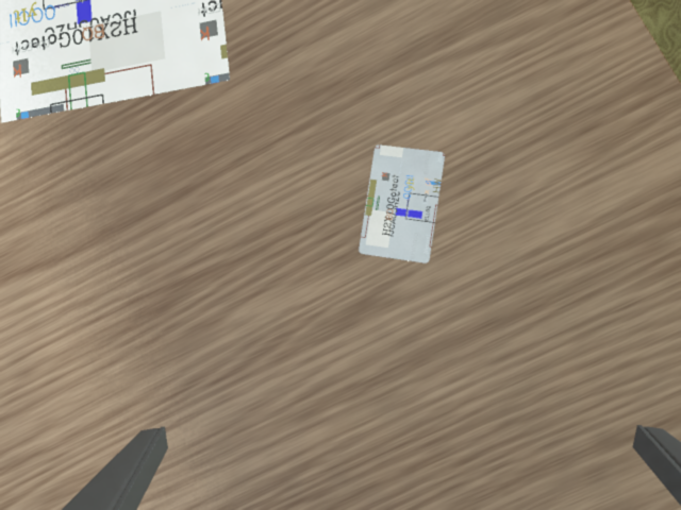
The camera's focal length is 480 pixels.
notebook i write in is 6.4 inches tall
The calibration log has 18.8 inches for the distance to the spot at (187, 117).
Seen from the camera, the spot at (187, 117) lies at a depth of 18.8 inches.
